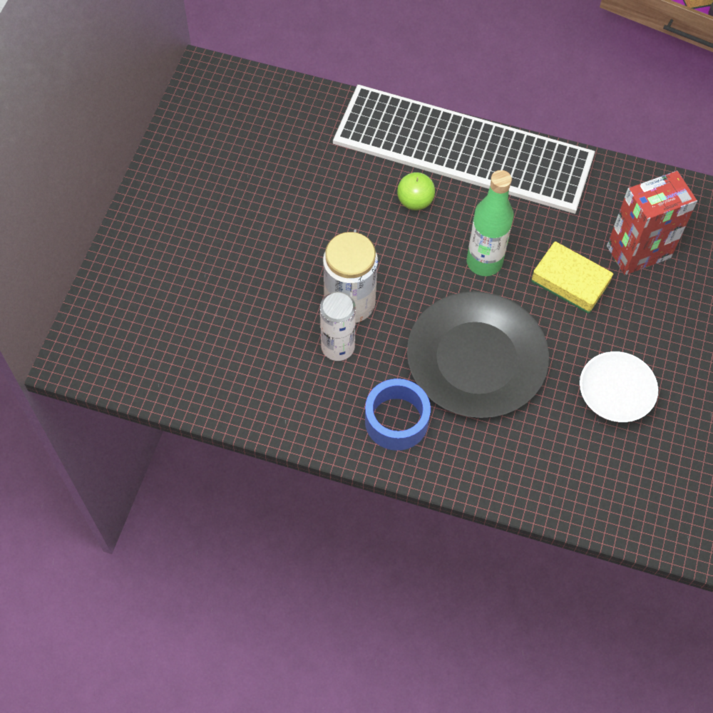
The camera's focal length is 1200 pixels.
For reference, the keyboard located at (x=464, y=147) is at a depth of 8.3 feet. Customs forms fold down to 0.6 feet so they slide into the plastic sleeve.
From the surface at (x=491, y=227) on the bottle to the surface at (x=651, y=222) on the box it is 1 foot.
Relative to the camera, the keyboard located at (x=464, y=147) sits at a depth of 8.3 feet.
